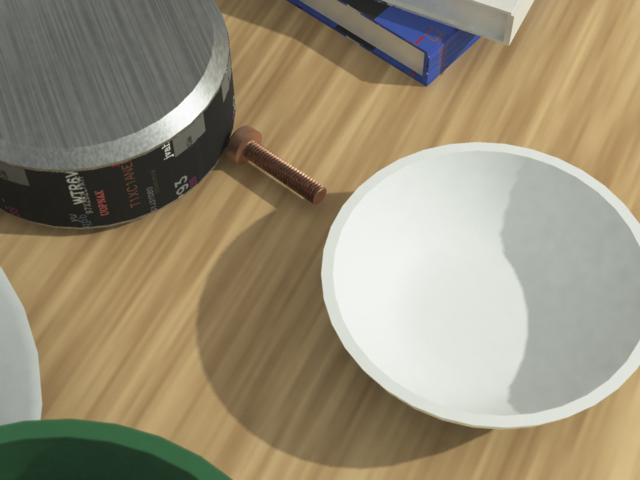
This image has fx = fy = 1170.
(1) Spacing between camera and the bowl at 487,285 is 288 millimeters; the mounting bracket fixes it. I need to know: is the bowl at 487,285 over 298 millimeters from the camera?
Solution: no
